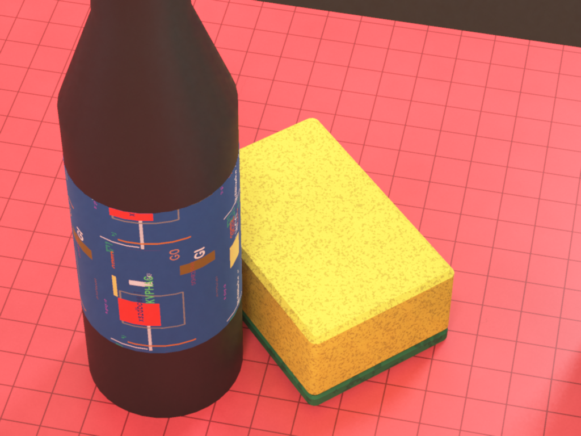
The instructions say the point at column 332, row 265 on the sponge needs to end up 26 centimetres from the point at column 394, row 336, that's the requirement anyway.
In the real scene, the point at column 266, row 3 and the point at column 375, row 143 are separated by 10.2 centimetres, point to point.
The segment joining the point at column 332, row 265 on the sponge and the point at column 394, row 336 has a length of 3.6 centimetres.
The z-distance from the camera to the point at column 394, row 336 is 69.3 centimetres.
